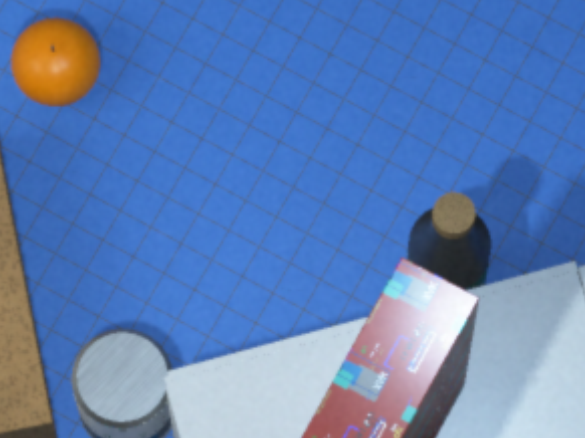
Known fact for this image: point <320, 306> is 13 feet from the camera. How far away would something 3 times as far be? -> It works out to 39 feet.
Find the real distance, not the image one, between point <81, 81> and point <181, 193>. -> It comes to 0.5 feet.
